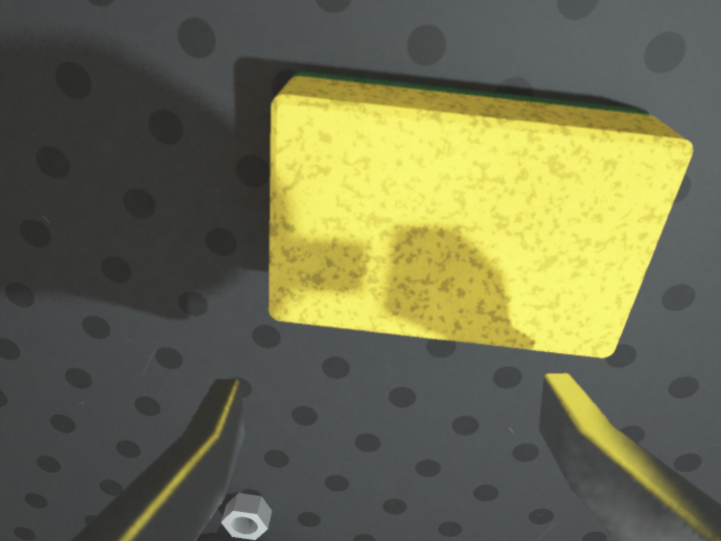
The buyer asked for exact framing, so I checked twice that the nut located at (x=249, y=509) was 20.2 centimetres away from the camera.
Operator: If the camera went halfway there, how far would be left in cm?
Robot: 10.1 centimetres
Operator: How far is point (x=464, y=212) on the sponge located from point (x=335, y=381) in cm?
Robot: 8 centimetres
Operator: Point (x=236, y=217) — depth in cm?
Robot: 15.2 centimetres
